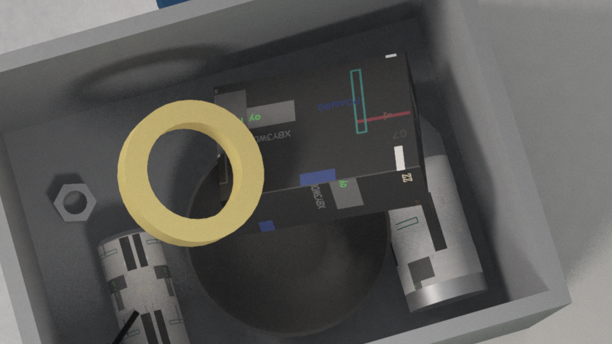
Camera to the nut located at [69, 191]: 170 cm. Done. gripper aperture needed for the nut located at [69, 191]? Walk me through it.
Distance = 170.0 cm (as stated)
Edges: (59, 213), (91, 193)
Span in the image = sqrt((91 - 59)**2 + (213 - 193)**2) = 38 px
Focal length ~ 1950 px
Actual span = distance * span in the image / focal length = 170.0 * 38 / 1950 = 3.3 cm
